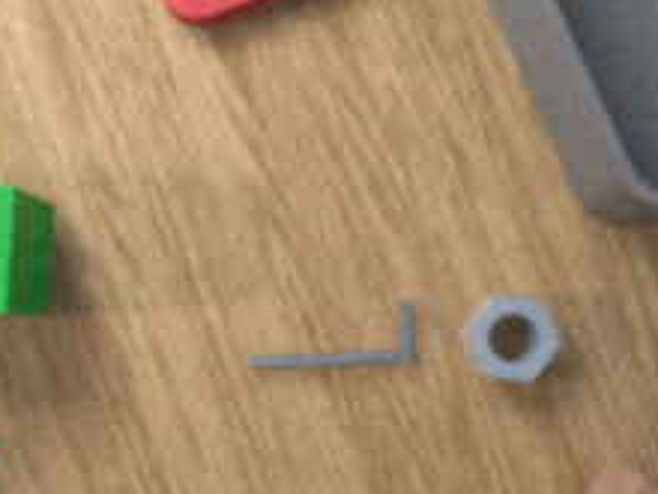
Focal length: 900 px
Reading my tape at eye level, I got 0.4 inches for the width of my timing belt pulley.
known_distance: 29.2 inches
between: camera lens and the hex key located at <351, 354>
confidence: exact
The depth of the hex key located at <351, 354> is 29.2 inches.
